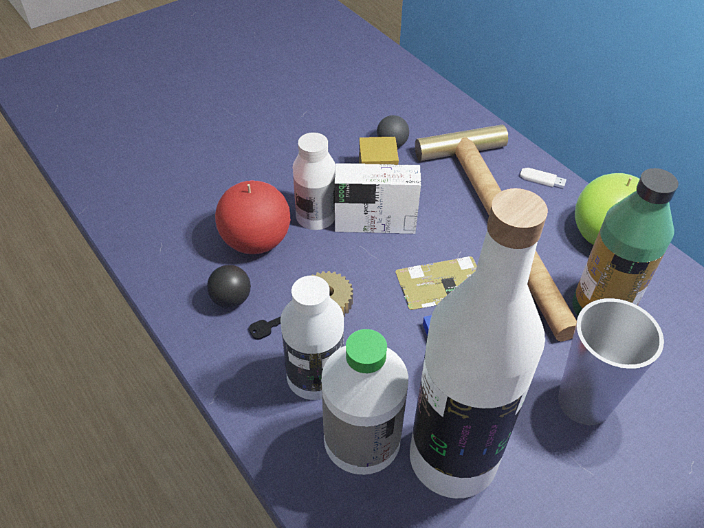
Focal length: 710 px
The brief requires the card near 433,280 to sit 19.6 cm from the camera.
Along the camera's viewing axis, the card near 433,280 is 74.1 cm out.
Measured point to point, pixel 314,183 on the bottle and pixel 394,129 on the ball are 16.3 cm apart.
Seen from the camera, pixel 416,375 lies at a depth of 66.8 cm.
